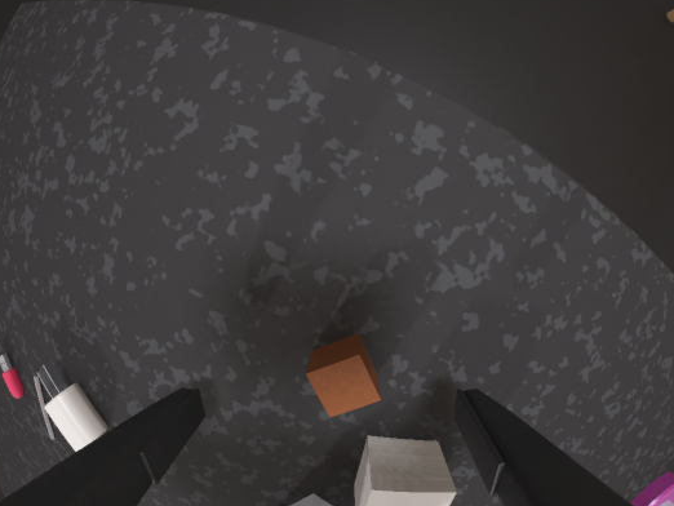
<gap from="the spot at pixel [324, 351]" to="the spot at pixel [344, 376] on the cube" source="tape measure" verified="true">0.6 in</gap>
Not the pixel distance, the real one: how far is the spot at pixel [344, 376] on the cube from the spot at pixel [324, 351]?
Going straight from the spot at pixel [344, 376] on the cube to the spot at pixel [324, 351] covers 0.6 in.
